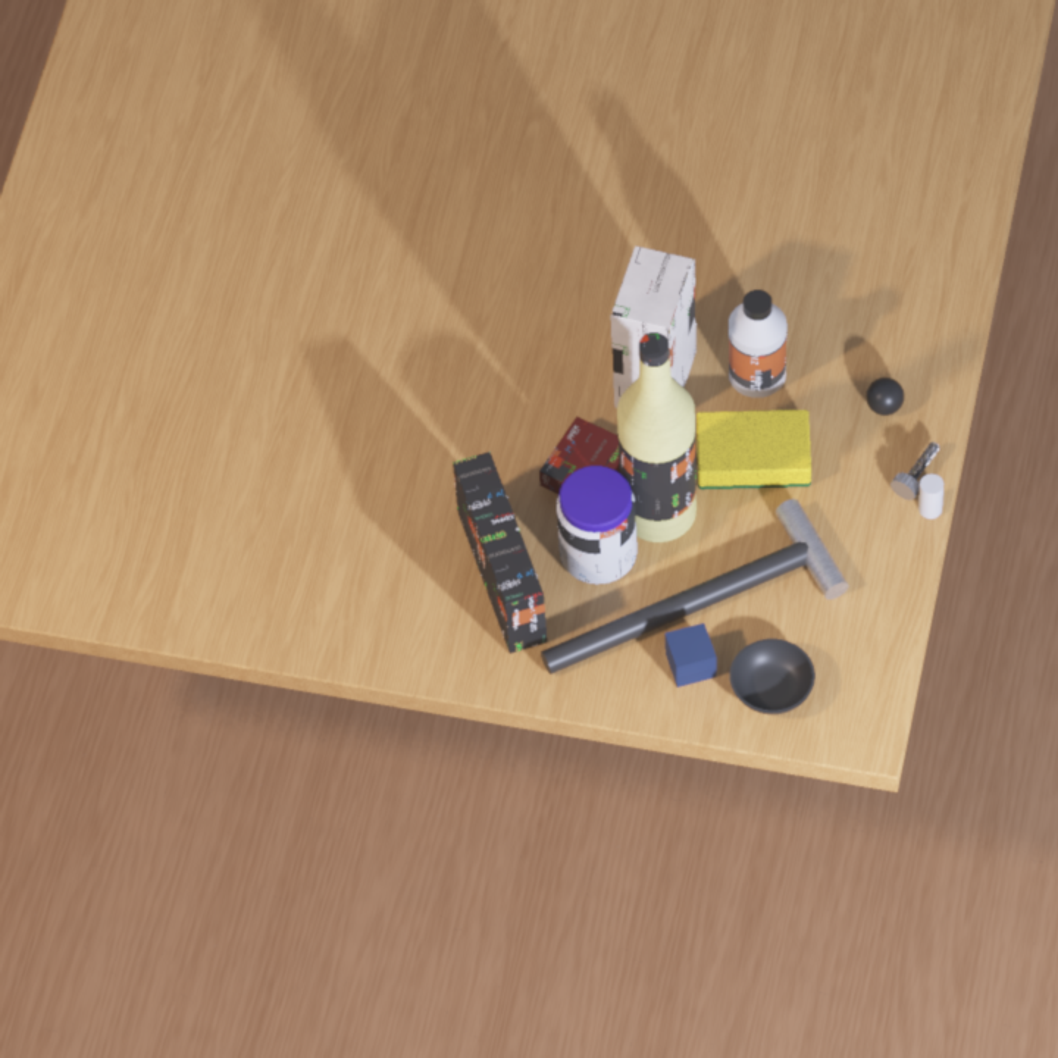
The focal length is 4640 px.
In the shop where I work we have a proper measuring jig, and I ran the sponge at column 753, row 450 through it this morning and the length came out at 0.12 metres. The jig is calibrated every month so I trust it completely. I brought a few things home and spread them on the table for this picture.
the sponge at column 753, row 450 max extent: 0.12 metres
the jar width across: 0.08 metres
